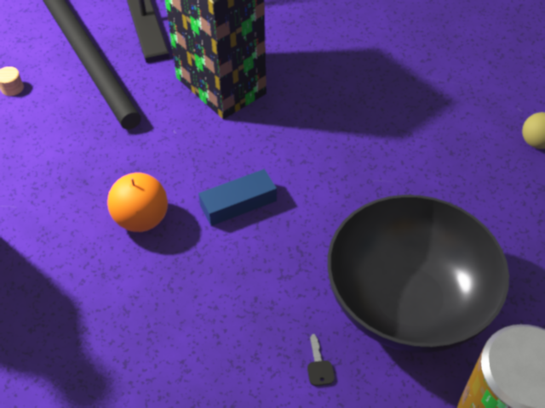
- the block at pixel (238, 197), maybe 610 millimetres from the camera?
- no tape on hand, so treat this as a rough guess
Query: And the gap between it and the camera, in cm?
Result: The depth is 77.7cm.
